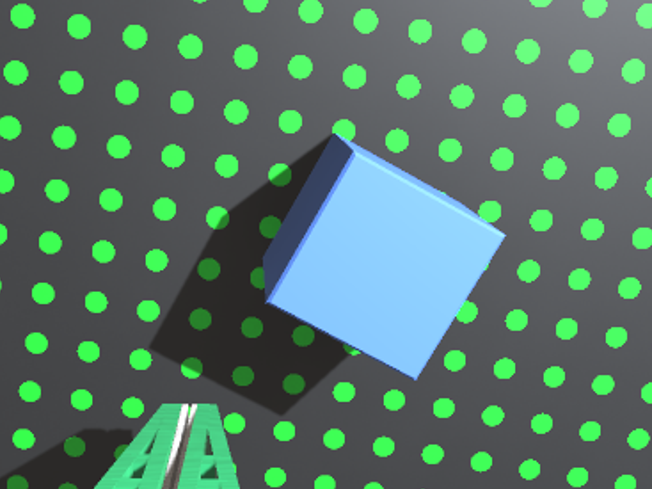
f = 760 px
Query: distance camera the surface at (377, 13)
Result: ~18.8 cm
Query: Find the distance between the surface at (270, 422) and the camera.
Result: ~21.3 cm
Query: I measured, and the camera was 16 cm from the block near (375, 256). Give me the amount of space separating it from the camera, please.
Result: 16 cm
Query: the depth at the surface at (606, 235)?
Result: ~20.3 cm
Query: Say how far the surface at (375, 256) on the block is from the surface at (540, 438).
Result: ~8.8 cm
